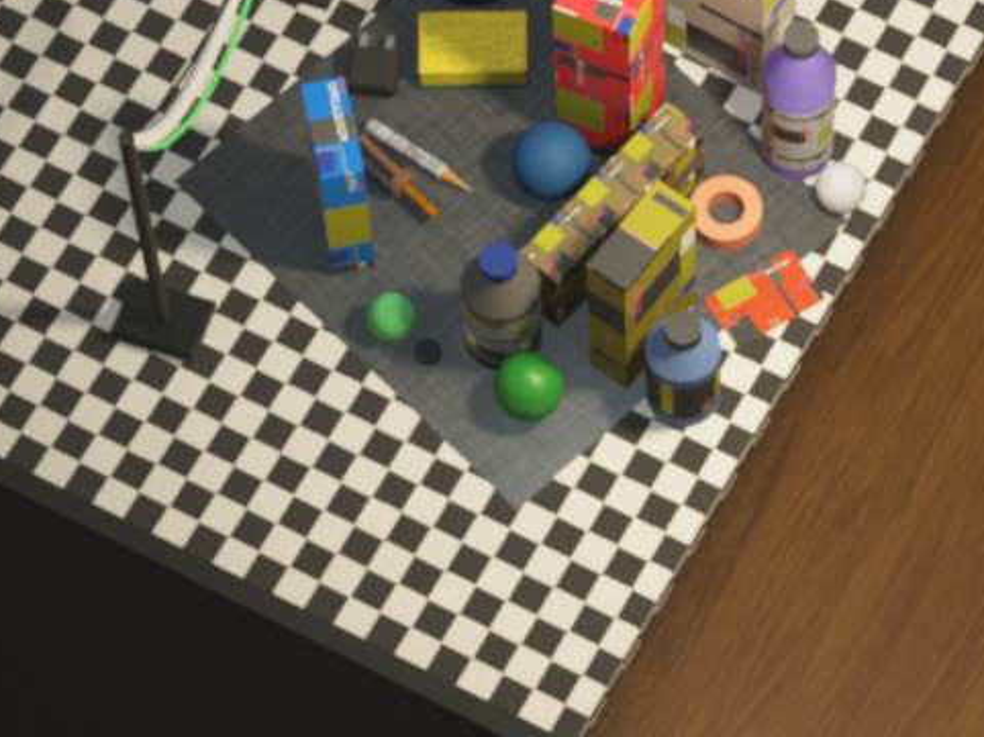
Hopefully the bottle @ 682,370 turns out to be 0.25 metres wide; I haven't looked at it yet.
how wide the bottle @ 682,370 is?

I'd put it at 0.06 metres.

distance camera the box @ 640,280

Its depth is about 4 metres.

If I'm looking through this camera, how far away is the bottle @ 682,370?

Somewhere near 4.05 metres.

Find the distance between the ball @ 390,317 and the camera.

Estimated at 4.13 metres.

